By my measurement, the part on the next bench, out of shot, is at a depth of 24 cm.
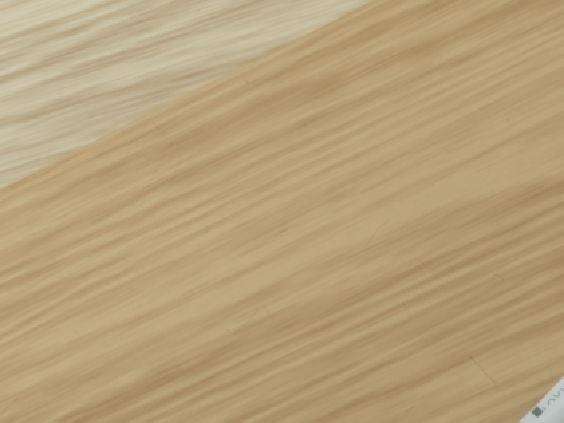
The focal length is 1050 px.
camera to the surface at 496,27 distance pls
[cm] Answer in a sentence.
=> The surface at 496,27 is at a depth of 41.8 cm.
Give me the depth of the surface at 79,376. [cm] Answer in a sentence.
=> The depth at the surface at 79,376 is 42.6 cm.
